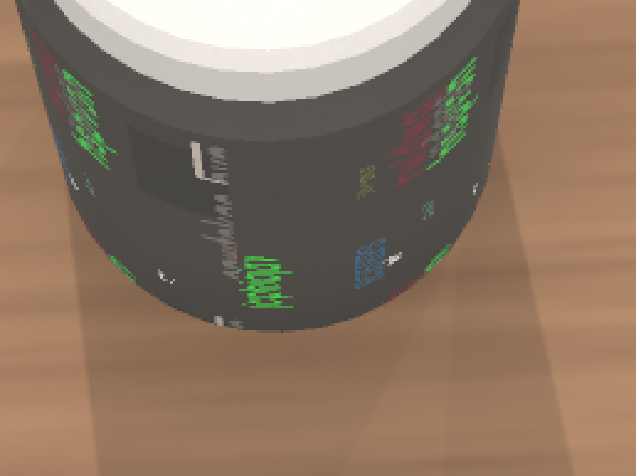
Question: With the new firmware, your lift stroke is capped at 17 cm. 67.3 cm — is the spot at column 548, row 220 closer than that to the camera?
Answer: yes

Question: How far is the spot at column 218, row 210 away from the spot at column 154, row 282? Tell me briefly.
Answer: I get 5.6 cm.

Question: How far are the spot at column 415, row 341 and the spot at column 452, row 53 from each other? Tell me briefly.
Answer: Around 10.5 cm.

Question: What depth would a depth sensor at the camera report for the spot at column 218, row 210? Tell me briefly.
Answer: It's 40.5 cm away.

